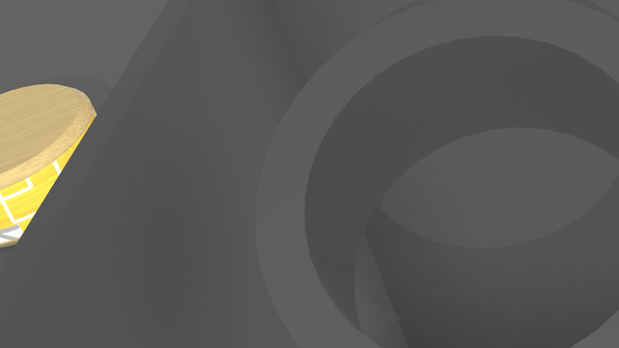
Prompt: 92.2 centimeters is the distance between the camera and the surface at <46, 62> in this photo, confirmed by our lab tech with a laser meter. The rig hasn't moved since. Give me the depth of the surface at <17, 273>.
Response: Approximately 35.5 centimeters

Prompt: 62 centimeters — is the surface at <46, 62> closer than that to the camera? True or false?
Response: False

